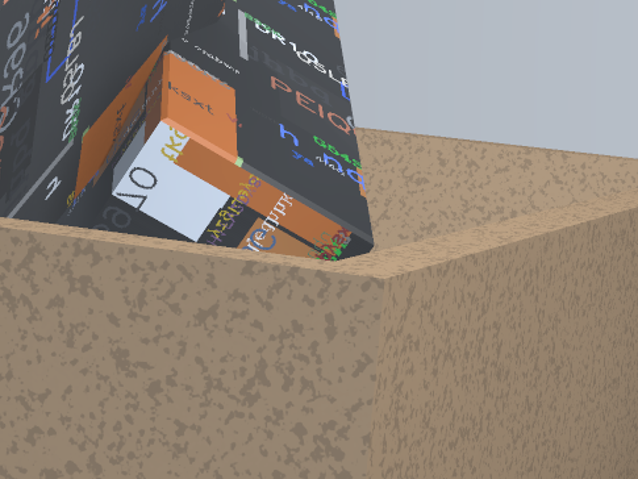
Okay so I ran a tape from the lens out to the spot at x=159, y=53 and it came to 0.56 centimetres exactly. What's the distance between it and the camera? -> 0.56 centimetres can't be right. It looks like about 37.3 centimetres.
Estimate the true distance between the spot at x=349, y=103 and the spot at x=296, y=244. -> About 6.2 centimetres.
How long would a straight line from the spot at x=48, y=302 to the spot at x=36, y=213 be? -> About 7.9 centimetres.
